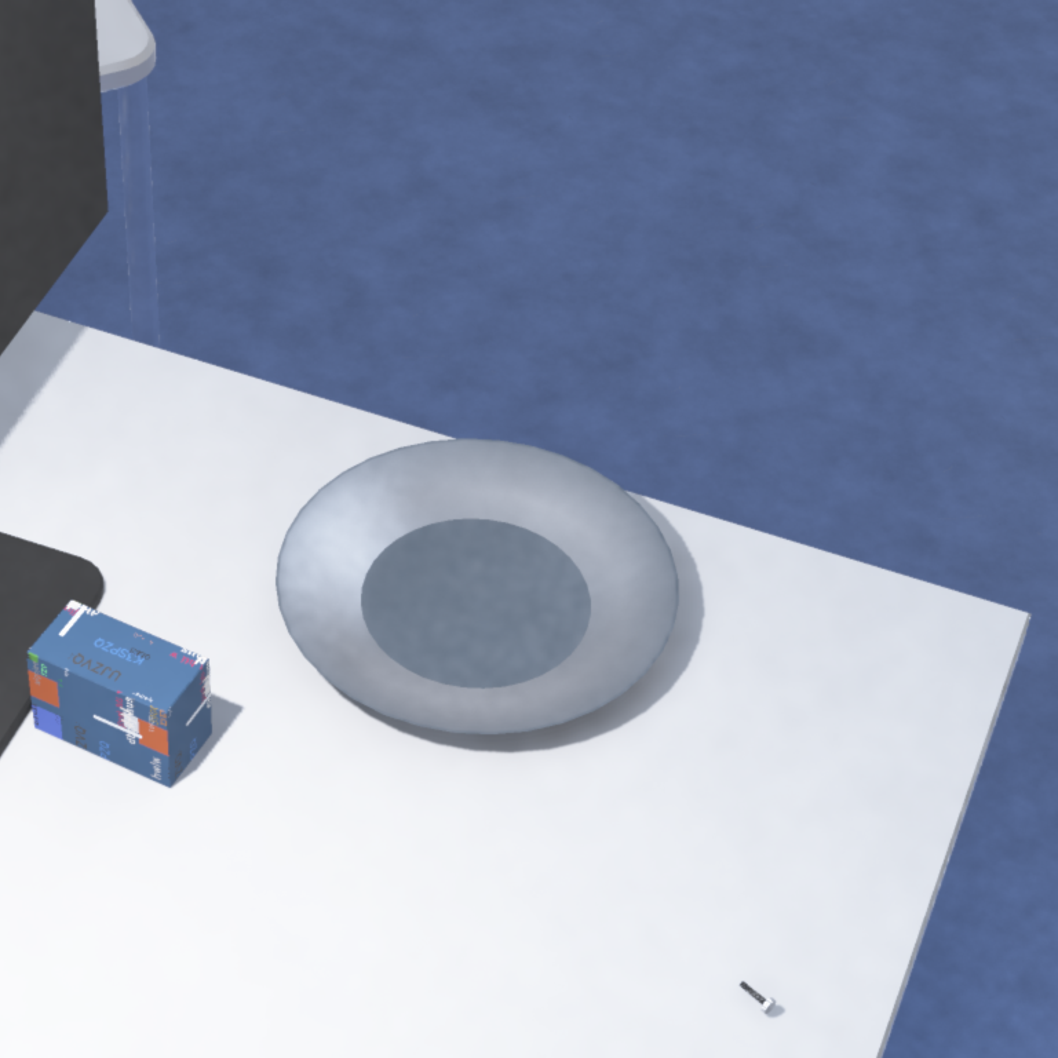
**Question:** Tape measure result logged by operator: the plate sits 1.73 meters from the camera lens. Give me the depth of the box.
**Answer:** 1.57 meters.

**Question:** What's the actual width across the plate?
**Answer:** 0.25 meters.

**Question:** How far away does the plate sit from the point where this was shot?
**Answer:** 1.73 meters.

